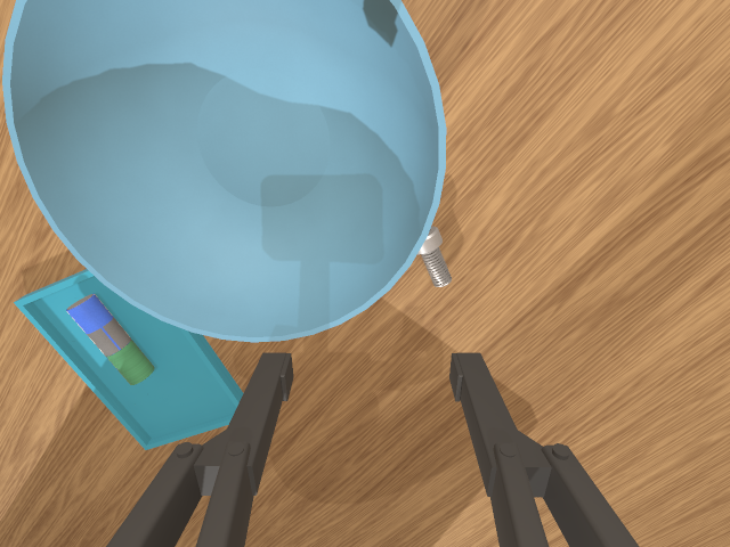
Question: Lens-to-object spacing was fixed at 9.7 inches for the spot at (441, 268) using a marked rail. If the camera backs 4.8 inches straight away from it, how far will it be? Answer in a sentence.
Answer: It works out to 14.5 inches.

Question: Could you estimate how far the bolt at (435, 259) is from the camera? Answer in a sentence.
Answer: It's 9.6 inches away.

